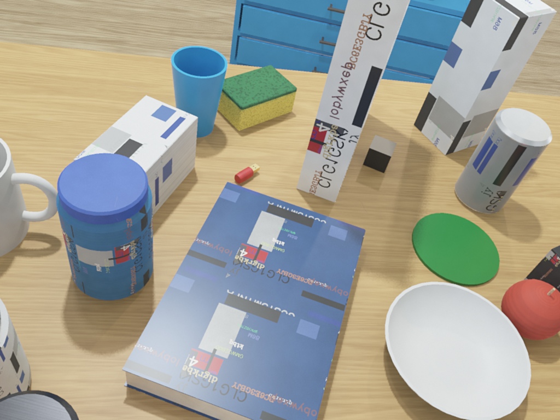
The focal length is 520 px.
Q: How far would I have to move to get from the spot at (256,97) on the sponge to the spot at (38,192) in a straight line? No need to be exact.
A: My estimate is 29cm.
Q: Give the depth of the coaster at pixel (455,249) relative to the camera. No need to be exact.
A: Close to 61cm.
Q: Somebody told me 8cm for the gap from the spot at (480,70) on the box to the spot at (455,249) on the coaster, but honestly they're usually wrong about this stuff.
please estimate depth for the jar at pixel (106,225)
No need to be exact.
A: Roughly 42cm.
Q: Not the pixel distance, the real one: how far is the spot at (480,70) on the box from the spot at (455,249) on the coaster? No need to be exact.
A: Around 22cm.
